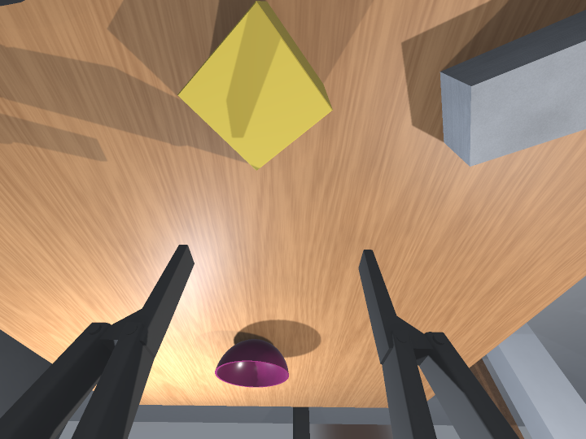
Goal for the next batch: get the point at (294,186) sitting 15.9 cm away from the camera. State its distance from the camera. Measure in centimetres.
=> 21.4 cm.
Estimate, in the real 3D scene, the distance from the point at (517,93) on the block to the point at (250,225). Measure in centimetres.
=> 20.6 cm.
